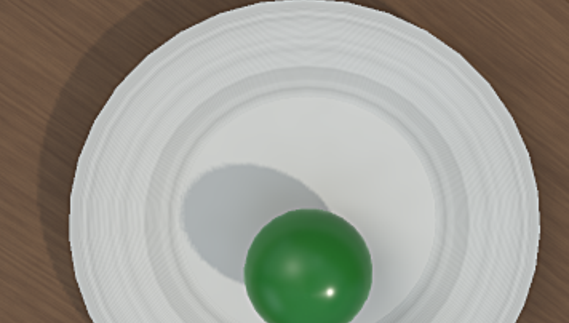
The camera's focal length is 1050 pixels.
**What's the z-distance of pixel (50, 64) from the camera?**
39.8 centimeters.

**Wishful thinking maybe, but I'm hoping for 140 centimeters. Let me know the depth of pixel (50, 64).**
39.8 centimeters.

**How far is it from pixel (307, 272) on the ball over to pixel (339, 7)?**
9.3 centimeters.

